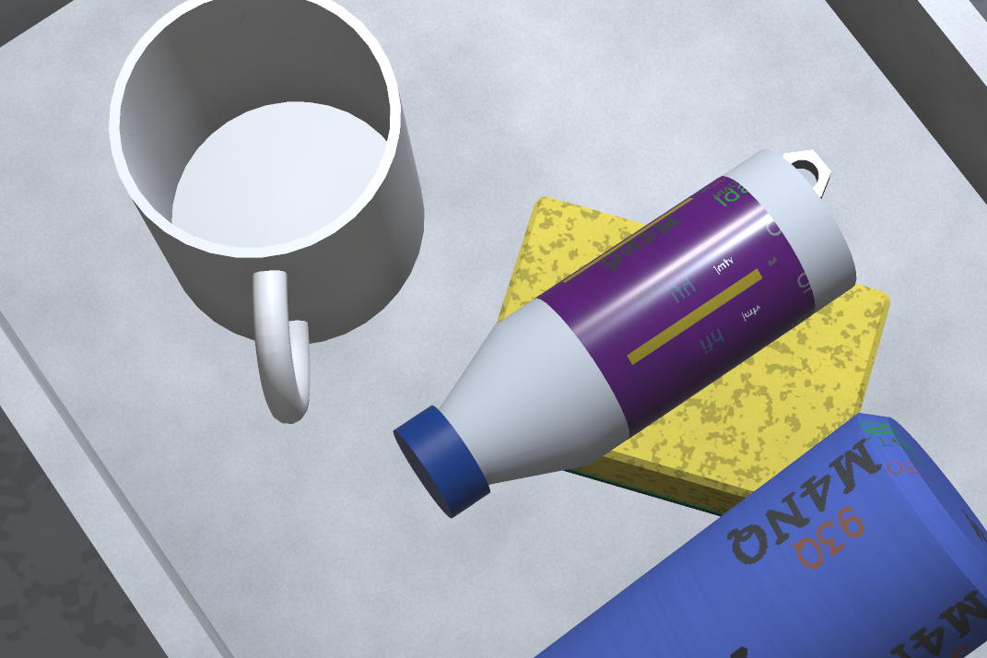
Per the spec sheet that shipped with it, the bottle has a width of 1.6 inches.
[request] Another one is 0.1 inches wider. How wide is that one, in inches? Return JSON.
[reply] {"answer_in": 1.7}
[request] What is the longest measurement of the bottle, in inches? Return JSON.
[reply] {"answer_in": 4.6}
